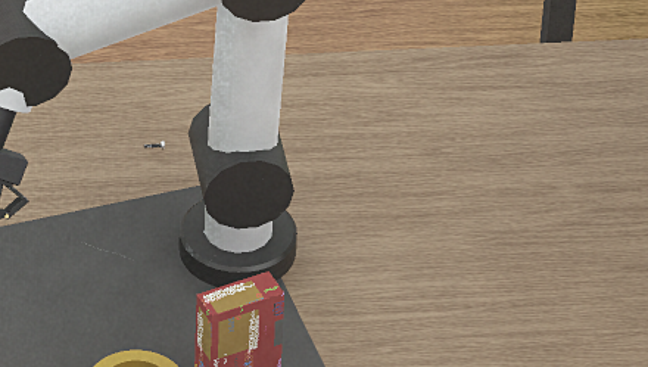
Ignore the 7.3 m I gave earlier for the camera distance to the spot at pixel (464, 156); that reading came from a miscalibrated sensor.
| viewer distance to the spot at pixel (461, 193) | 4.54 m. |
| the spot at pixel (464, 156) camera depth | 4.59 m. |
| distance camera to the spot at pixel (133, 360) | 4.25 m. |
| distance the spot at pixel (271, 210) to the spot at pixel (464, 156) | 0.34 m. |
